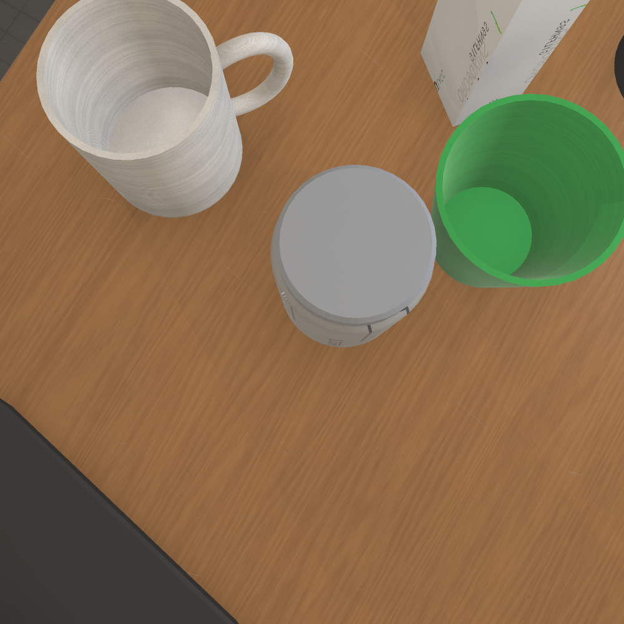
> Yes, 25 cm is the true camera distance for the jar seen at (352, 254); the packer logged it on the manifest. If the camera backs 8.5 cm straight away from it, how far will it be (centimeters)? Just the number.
33.5
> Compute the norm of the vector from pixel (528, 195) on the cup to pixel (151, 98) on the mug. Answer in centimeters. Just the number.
22
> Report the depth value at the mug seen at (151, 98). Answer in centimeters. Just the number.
37.3
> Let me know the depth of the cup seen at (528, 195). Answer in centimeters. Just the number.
35.5
